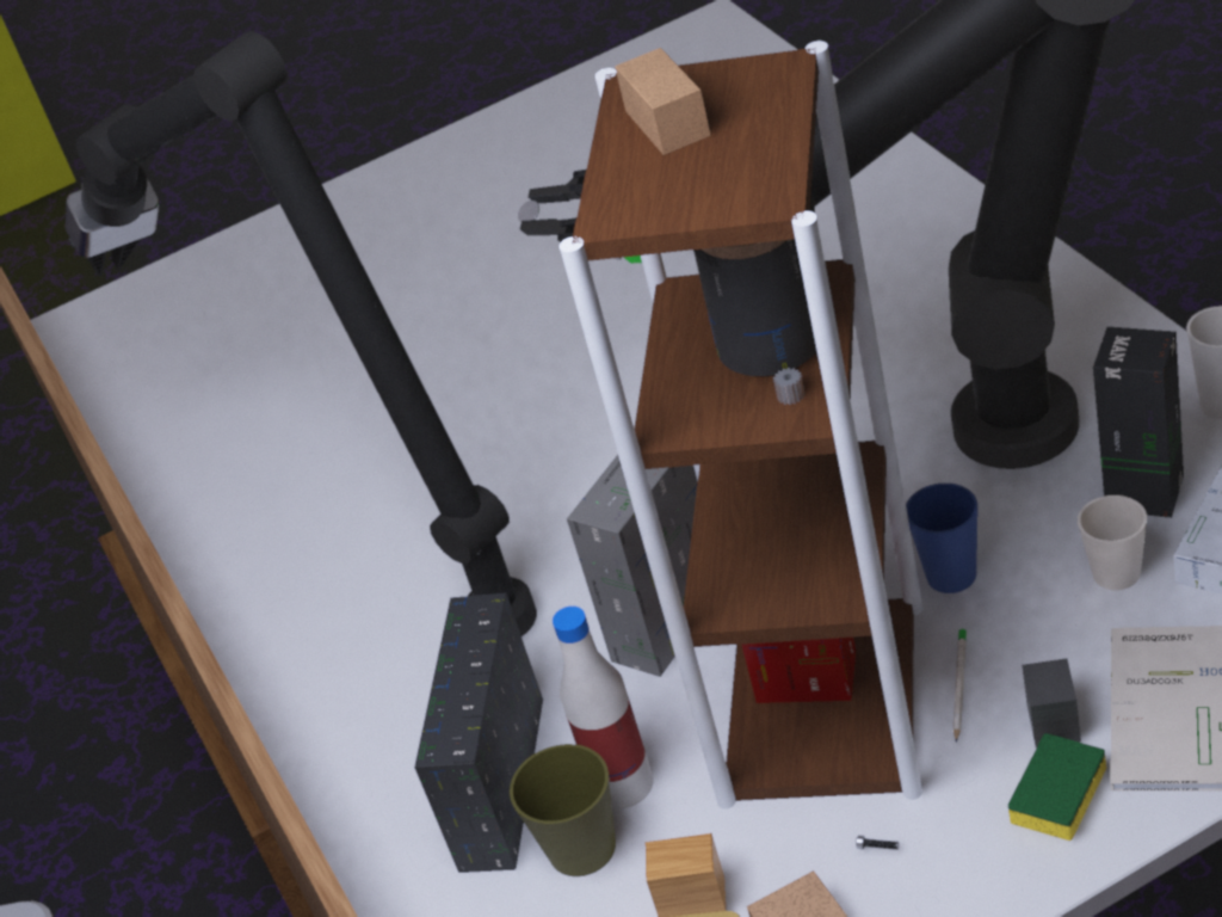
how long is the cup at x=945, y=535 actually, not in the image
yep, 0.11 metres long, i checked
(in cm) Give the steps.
Physical size: about 11.0 cm (from the question)
No estimate is needed, so the answer is 11.0 cm.
